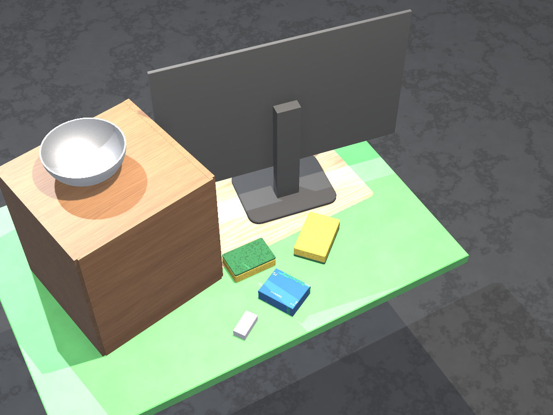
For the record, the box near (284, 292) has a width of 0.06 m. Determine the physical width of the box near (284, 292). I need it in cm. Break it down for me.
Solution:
True size: about 6.0 cm (as stated)
Answer: 6.0 cm
